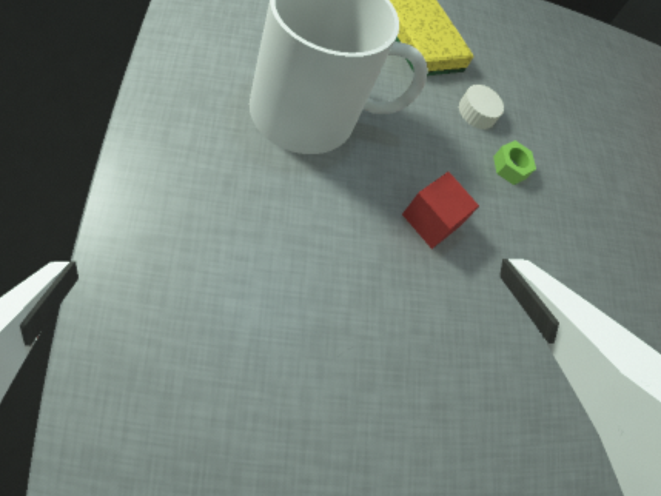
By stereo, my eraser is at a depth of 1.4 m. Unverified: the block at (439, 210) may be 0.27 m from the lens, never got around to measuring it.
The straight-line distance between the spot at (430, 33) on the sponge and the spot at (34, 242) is 1.074 m.
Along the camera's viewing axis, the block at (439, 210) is 0.389 m out.
